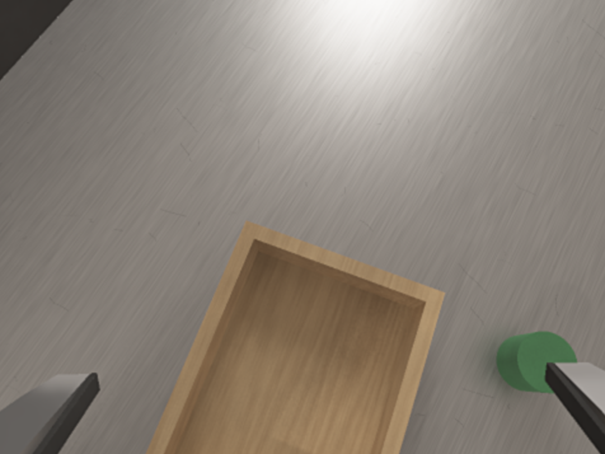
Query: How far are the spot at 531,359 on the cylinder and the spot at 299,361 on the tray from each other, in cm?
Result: The 3D distance between the spot at 531,359 on the cylinder and the spot at 299,361 on the tray comes to 11.4 cm.
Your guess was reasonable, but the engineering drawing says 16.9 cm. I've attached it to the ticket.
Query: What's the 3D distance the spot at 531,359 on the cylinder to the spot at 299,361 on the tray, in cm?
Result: Measured point to point, the spot at 531,359 on the cylinder and the spot at 299,361 on the tray are 16.9 cm apart.
